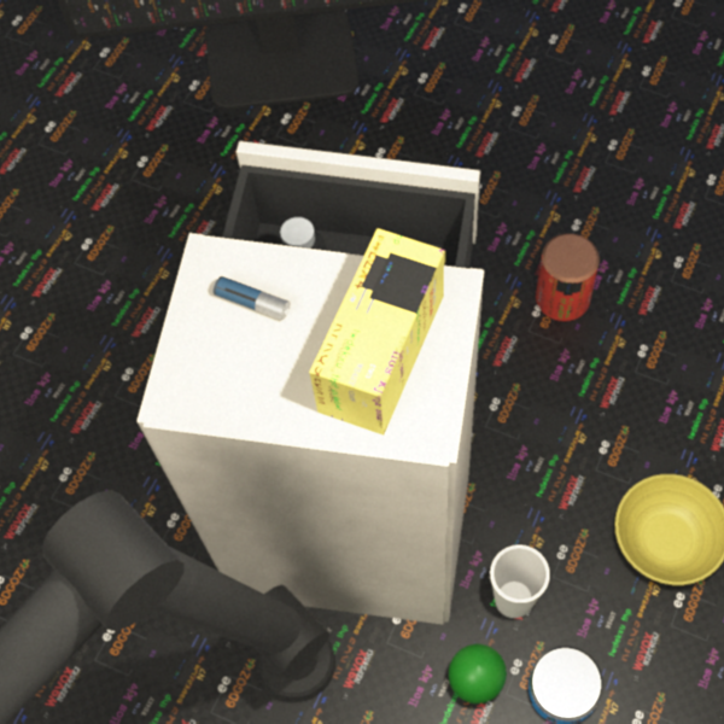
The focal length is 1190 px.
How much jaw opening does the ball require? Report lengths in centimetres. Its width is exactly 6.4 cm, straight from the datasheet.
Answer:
6.4 cm
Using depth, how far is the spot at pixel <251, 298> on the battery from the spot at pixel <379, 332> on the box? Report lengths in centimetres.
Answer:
around 14.3 cm
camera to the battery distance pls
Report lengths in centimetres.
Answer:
around 101.5 cm
